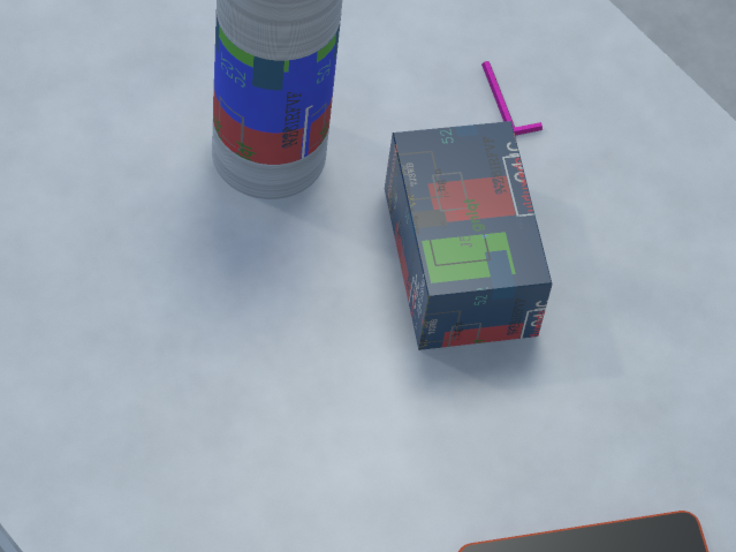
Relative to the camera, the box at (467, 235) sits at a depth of 1.44 m.
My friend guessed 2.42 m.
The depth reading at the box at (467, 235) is 1.44 m.
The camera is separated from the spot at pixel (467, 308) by 1.43 m.
